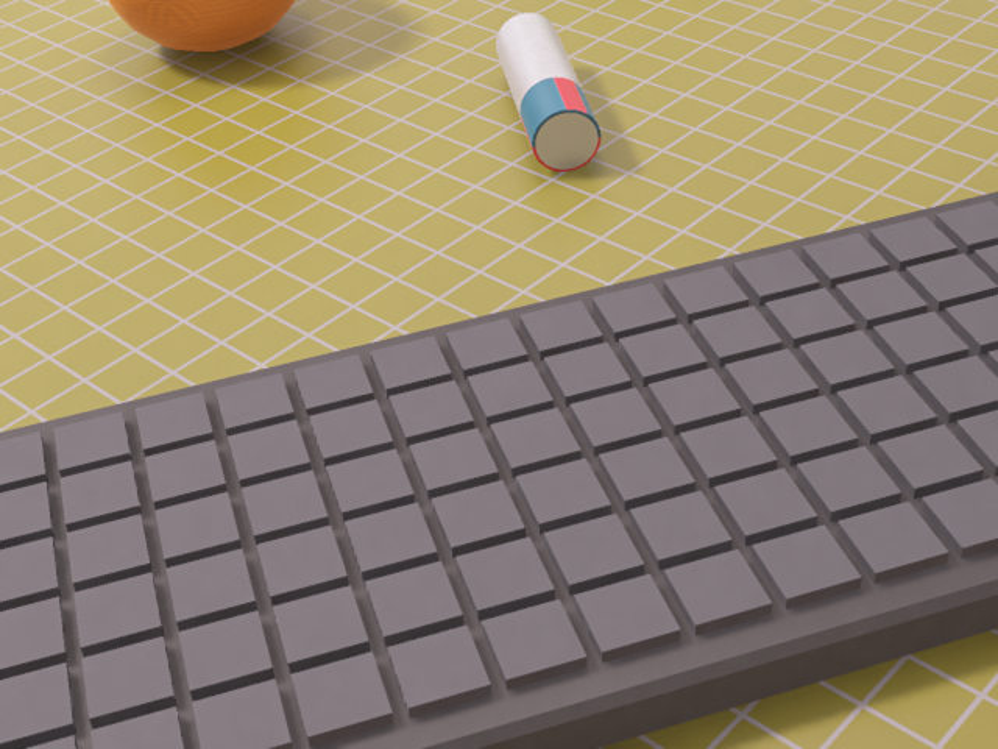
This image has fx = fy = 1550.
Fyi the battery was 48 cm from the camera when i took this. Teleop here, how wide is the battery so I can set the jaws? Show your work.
Depth = 48.0 cm (given)
Edge pixels: (516, 104), (578, 79)
Size in pixels = √((578 − 516)² + (104 − 79)²) = 67 px
Physical size = depth × size in pixels / focal length = 48.0 × 67 / 1550 = 2.1 cm
